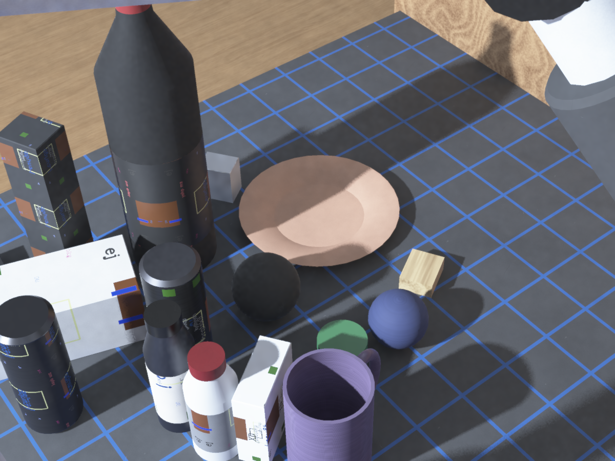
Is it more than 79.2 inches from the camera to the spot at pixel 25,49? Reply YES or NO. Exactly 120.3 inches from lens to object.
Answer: YES
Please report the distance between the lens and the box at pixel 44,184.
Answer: 43 inches
